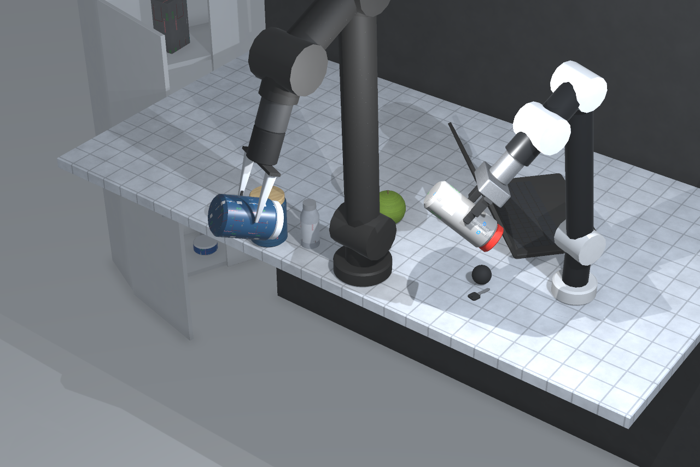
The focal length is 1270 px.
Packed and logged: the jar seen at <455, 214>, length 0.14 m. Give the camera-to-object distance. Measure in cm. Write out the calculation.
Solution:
True size = 14.0 cm (from the question)
Edge pixels: (429, 190), (496, 242)
Size in pixels = √((496 − 429)² + (242 − 190)²) = 85 px
Depth = focal length × true size ÷ size in pixels = 1270 × 14.0 ÷ 85 = 209.2 cm
